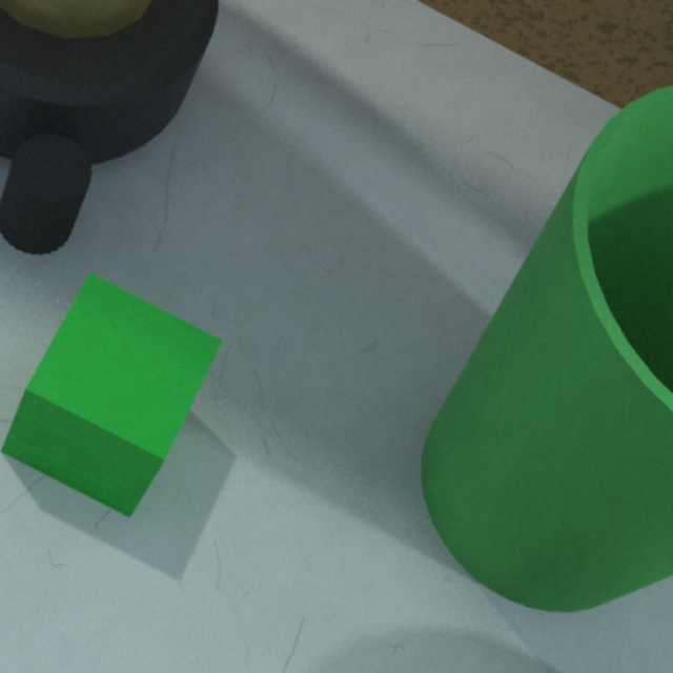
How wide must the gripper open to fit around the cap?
My estimate is 0.019 m.
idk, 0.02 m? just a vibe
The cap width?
About 0.019 m.
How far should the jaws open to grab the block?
About 0.034 m across.
